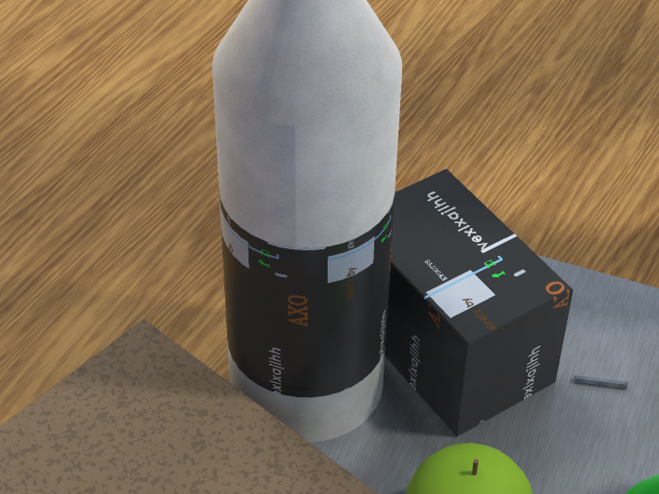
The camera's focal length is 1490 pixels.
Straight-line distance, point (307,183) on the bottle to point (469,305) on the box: 14.9 centimeters.
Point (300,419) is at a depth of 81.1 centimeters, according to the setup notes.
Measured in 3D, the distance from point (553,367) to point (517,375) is 3 centimeters.
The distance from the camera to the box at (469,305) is 79 centimeters.
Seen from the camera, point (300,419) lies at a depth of 81.1 centimeters.
